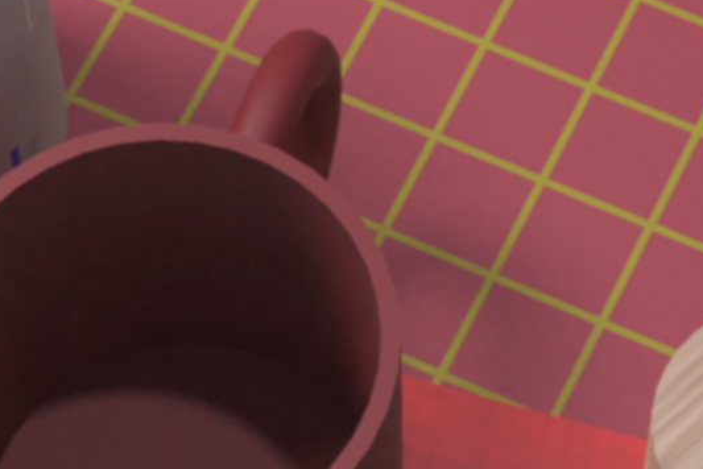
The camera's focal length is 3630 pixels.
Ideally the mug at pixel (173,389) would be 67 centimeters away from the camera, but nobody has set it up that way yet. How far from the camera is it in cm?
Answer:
63.6 centimeters.
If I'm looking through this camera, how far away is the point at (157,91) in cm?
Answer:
66.9 centimeters.
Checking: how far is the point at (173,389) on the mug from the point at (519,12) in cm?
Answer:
10.1 centimeters.
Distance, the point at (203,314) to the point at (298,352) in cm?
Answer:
1.8 centimeters.
